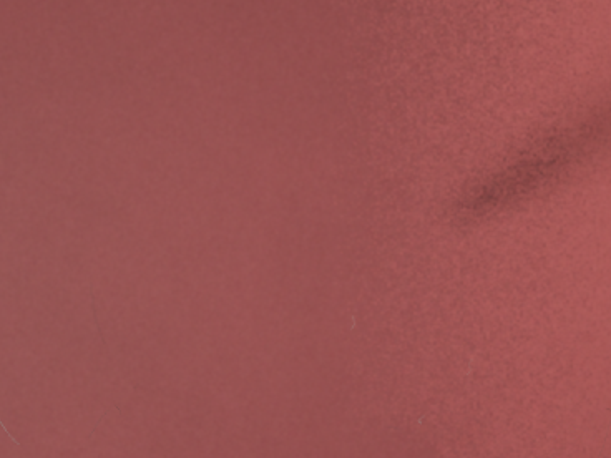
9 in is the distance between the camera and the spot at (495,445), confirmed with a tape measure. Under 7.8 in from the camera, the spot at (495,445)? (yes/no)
no
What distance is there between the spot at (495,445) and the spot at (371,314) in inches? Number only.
2.7
